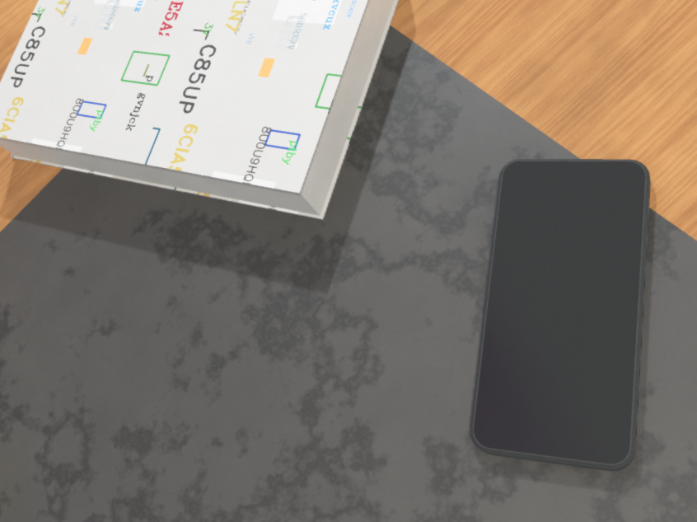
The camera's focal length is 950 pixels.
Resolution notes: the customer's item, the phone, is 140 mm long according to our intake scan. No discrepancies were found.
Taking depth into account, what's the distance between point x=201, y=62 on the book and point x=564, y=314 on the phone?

approximately 234 mm

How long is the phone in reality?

140 mm

